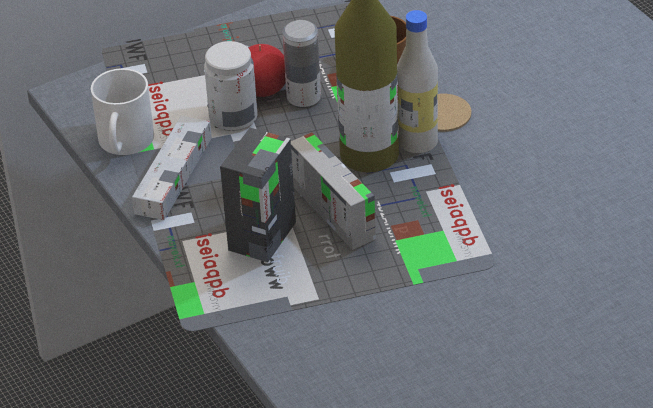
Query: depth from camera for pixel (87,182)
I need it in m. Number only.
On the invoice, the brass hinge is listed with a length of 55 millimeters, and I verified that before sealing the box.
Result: 3.58
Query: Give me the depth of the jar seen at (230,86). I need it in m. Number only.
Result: 3.04
